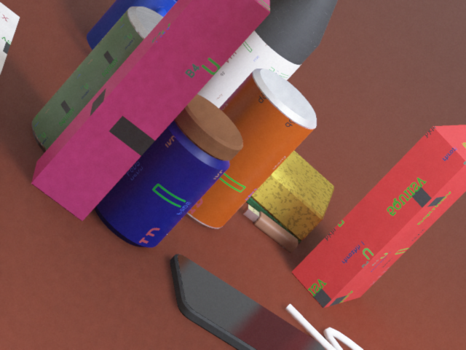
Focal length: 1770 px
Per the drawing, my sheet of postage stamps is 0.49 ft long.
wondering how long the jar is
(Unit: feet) About 0.4 ft.
